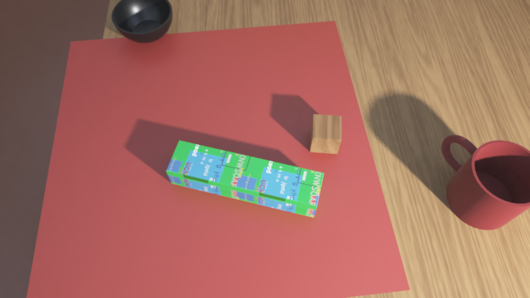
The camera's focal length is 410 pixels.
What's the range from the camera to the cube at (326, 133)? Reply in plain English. About 0.521 m.
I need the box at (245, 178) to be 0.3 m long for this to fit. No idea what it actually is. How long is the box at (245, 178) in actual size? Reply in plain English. 0.184 m.
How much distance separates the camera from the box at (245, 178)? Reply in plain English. Somewhere near 0.489 m.
